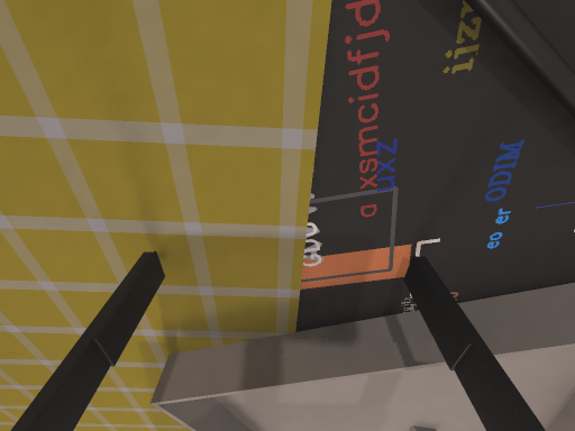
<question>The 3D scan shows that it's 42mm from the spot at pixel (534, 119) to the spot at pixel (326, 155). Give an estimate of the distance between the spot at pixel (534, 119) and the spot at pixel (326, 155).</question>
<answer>42mm</answer>
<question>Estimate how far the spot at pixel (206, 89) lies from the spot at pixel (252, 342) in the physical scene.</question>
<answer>85mm</answer>
